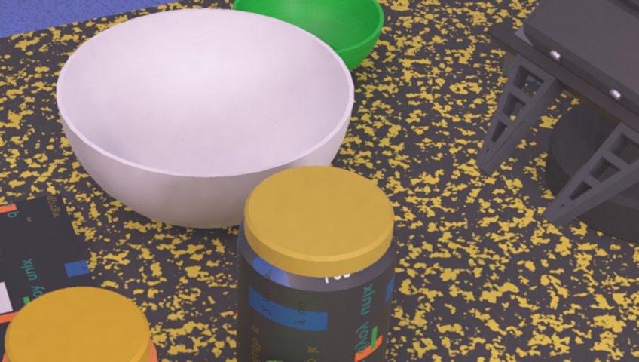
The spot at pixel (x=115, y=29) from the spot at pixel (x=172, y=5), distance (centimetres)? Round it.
19
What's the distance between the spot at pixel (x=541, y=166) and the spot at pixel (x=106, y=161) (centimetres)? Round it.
32
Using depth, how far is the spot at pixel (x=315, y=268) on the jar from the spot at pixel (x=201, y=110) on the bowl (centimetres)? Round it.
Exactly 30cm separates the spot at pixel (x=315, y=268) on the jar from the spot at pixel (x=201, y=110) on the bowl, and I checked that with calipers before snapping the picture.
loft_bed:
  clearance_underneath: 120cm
30
